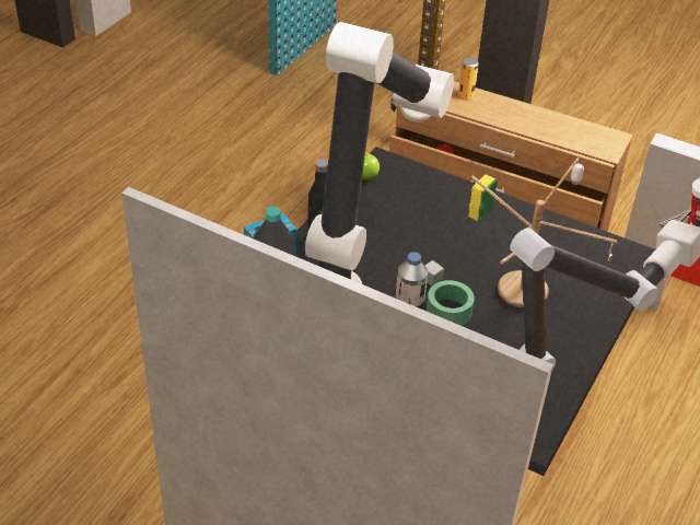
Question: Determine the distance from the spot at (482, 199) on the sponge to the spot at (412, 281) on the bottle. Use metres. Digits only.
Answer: 0.25

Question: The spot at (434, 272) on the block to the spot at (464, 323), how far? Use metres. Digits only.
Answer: 0.15

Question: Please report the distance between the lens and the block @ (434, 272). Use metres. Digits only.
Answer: 2.52

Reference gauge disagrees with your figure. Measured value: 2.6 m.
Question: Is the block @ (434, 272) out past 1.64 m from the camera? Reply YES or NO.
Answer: YES

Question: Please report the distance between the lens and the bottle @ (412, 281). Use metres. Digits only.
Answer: 2.49

